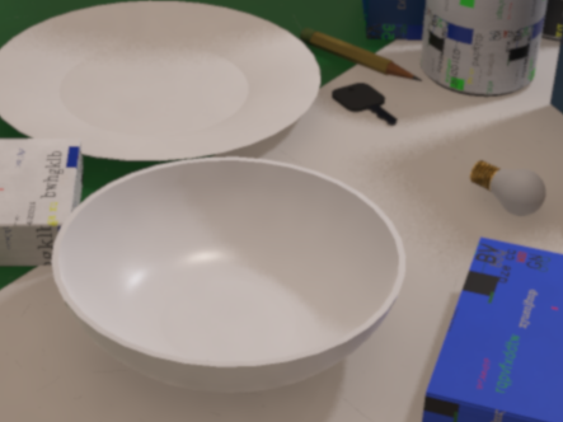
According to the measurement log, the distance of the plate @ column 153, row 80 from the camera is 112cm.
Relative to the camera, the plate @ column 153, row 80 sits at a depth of 112cm.
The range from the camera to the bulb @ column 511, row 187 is 96cm.
